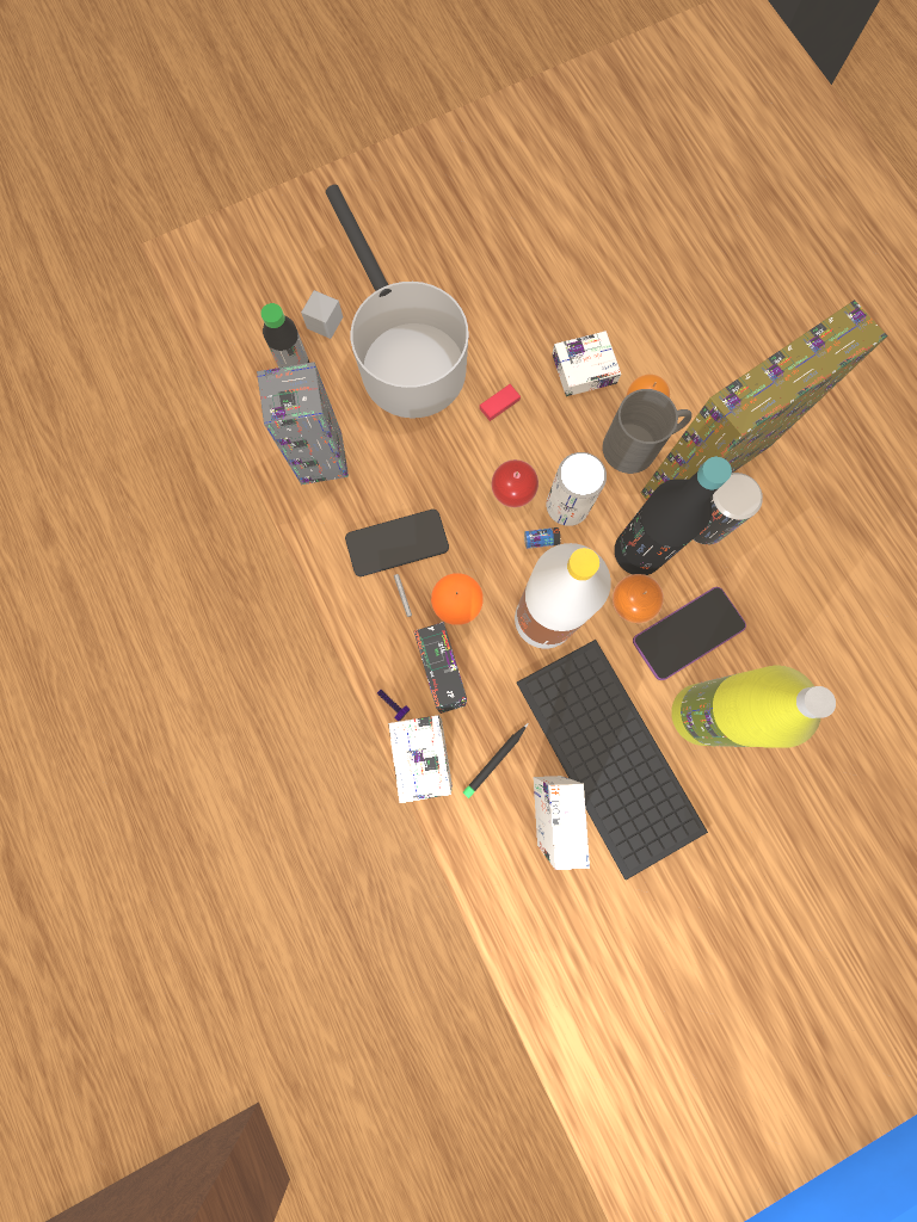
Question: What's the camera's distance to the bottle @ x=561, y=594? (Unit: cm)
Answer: Approximately 70 cm.

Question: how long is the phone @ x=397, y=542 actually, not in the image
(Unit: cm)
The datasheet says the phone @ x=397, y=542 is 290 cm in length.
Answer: It looks closer to 14.3 cm, so I'd double-check that 290 cm.

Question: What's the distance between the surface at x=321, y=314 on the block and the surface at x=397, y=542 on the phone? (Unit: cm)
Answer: That's roughly 37.5 cm.

